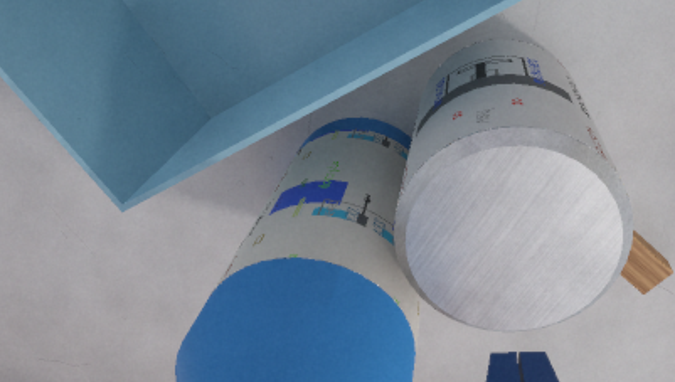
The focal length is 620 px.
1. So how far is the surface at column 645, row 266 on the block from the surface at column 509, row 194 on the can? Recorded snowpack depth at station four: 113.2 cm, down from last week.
15.3 cm
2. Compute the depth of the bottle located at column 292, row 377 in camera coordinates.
15.8 cm
